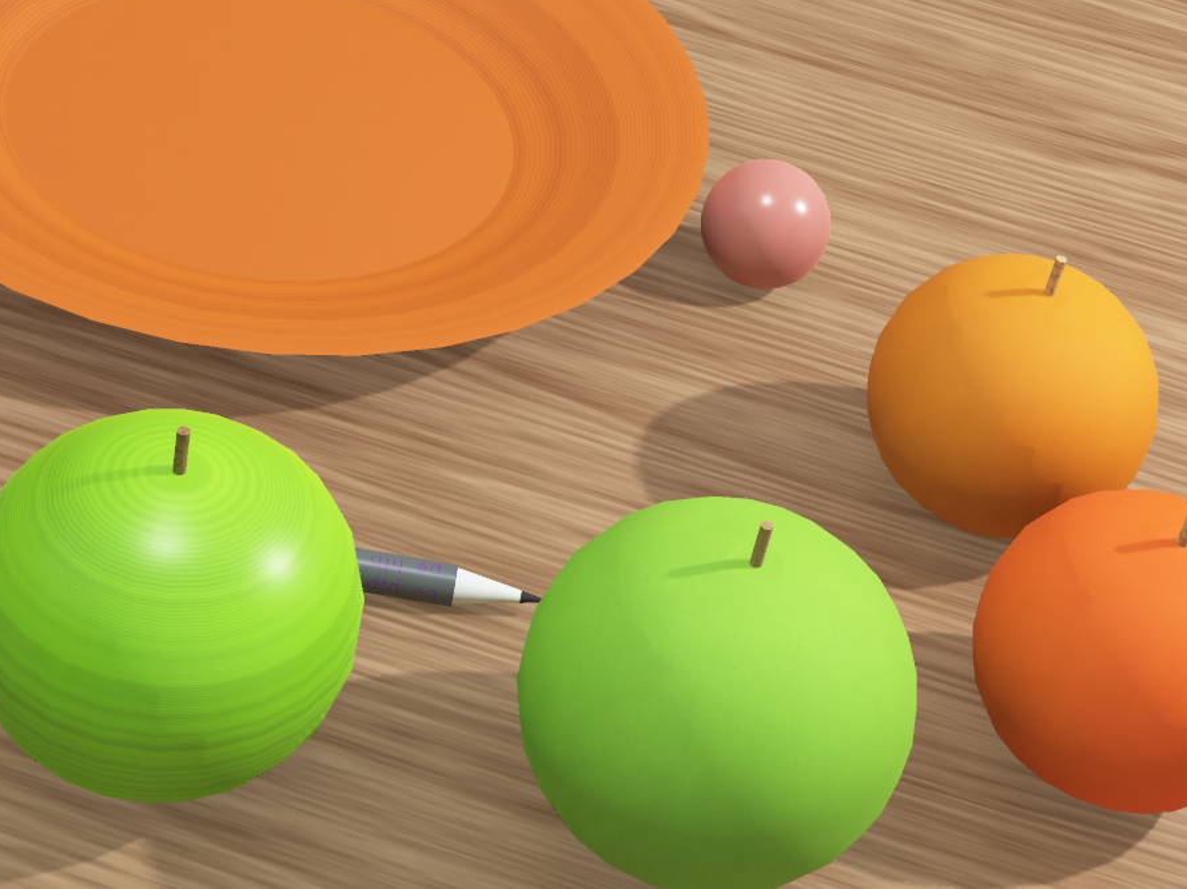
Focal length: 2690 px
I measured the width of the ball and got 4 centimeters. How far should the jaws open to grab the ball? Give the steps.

Real size = 4.0 cm (given)
So the width is 4.0 cm.
